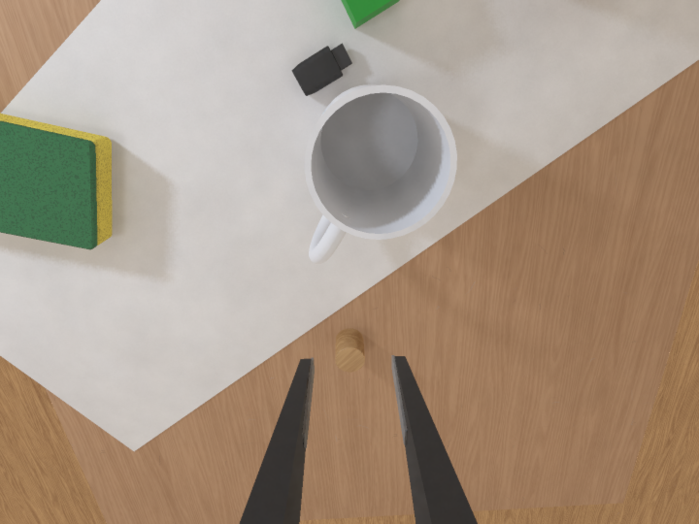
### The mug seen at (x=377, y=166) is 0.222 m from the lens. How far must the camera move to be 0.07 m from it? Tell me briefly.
That would be 0.152 m.

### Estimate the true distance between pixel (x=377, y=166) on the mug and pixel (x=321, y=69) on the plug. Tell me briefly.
I get 0.056 m.

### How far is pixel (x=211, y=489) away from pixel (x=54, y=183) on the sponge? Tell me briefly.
0.257 m

